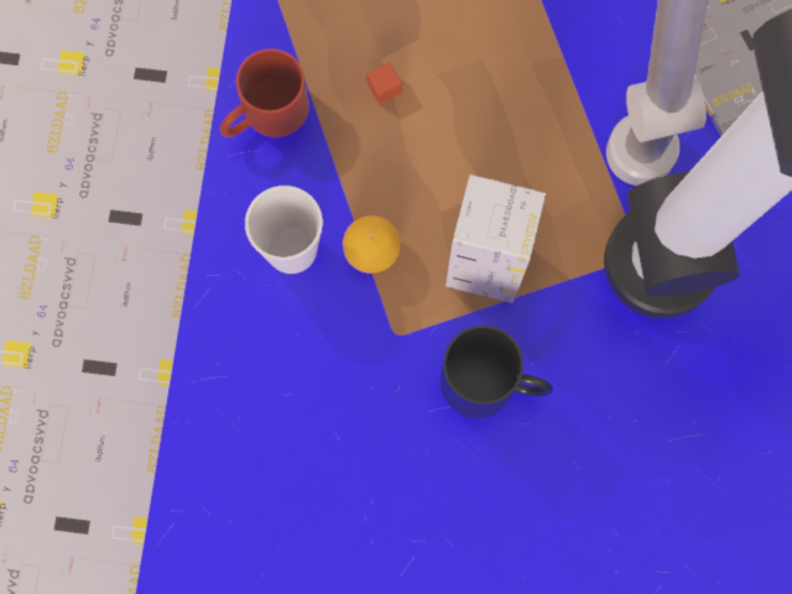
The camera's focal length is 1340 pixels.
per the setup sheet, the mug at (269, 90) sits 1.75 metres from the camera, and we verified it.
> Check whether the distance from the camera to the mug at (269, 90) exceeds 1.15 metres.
yes
